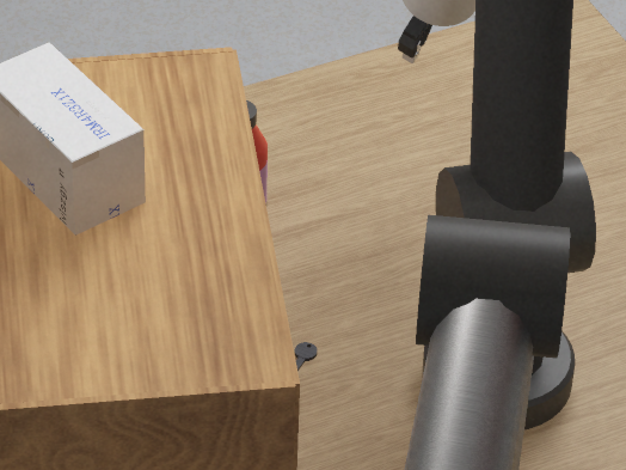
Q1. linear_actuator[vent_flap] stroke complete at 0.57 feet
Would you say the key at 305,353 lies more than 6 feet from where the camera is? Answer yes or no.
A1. Yes.

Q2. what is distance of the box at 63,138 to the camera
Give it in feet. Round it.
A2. Roughly 6 feet.

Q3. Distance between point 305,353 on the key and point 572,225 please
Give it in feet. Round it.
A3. Roughly 1 foot.

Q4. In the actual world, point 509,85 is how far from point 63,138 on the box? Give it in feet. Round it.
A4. Roughly 1 foot.

